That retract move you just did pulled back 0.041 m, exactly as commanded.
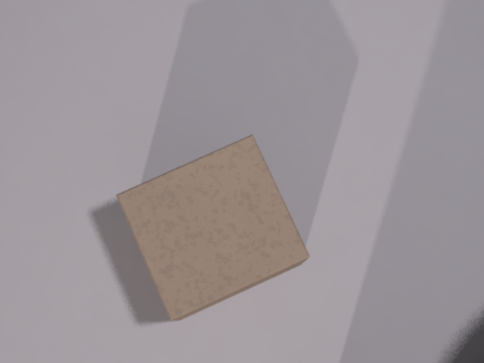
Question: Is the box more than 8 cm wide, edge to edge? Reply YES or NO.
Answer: NO

